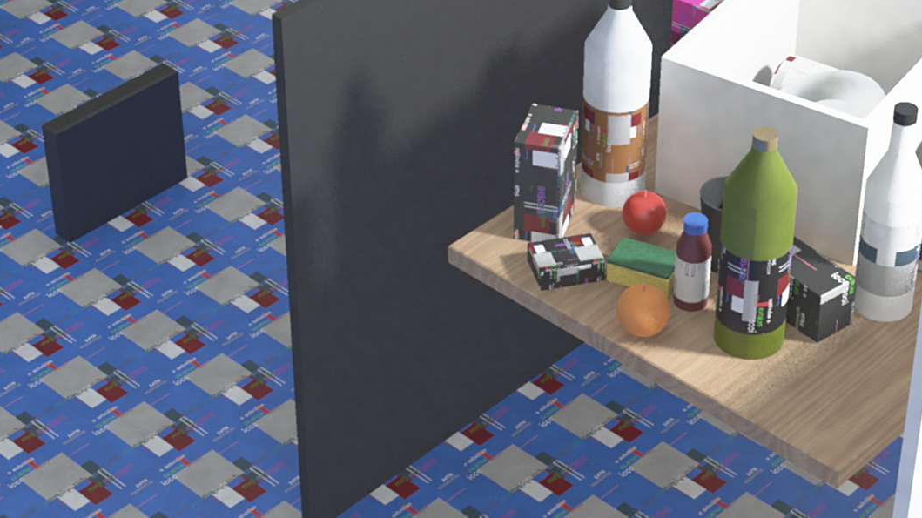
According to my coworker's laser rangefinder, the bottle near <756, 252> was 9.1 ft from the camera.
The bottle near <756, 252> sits 9.1 ft from the camera.
